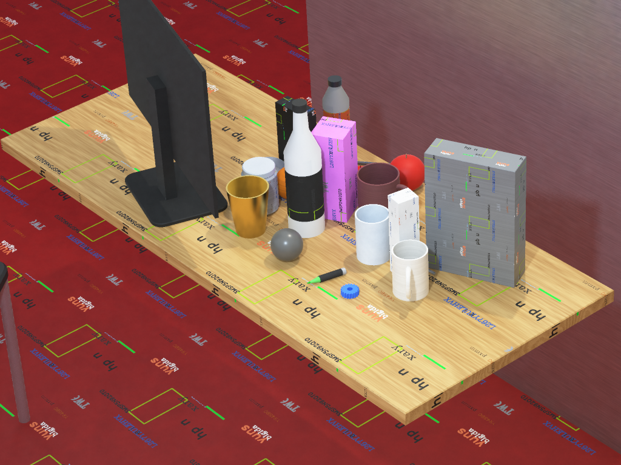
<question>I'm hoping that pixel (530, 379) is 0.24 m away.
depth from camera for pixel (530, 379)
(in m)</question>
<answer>4.98 metres</answer>
